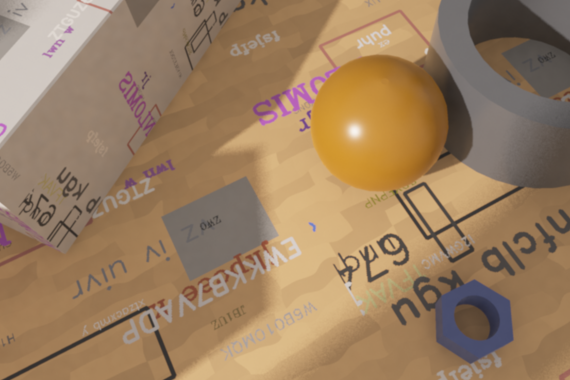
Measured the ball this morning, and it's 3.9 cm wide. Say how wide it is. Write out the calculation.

Real size = 3.9 cm (your figure)
No estimate is needed, so the answer is 3.9 cm.
